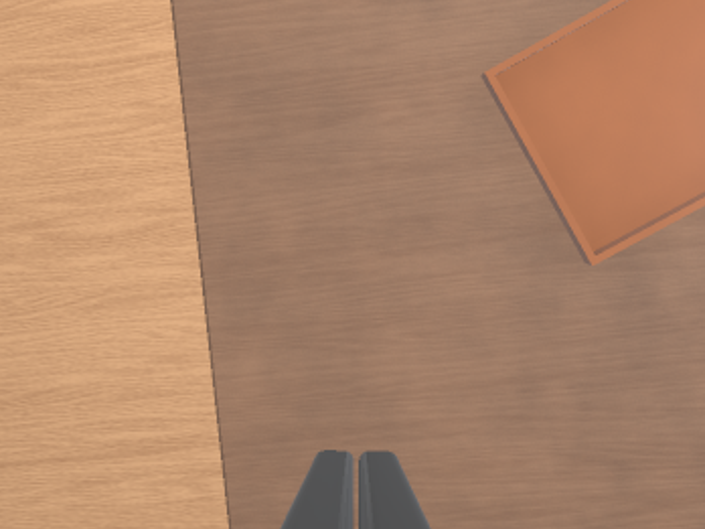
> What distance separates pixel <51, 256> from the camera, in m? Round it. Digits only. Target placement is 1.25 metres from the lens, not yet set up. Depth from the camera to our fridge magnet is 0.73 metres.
1.12
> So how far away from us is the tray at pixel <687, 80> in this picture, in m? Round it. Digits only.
0.37
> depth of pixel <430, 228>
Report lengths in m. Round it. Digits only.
0.38
